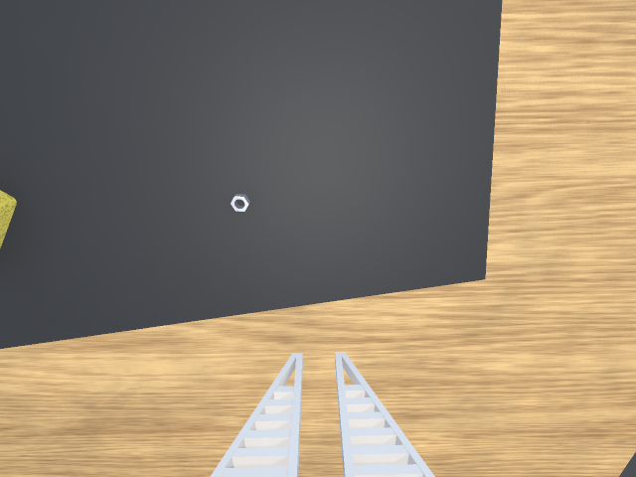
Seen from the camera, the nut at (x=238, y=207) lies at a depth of 19.6 cm.
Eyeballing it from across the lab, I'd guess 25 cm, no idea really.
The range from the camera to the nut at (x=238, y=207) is 19.6 cm.
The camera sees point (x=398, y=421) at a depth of 29 cm.
